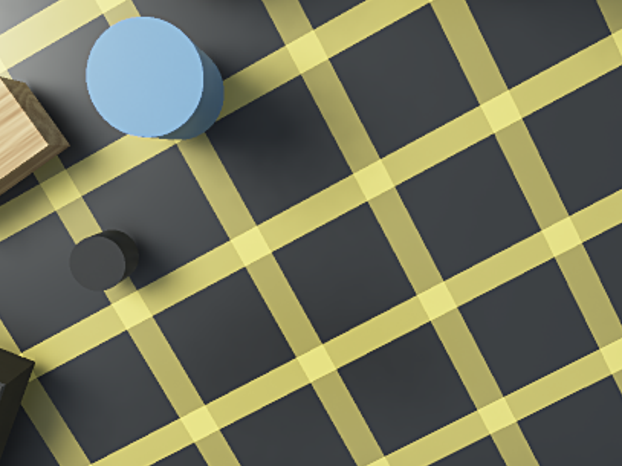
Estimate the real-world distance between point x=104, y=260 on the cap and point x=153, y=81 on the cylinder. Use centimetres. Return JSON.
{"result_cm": 6.2}
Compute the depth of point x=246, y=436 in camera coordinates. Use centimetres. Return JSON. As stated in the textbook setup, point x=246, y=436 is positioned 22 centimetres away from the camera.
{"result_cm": 22}
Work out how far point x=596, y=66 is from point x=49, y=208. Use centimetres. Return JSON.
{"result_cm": 18.3}
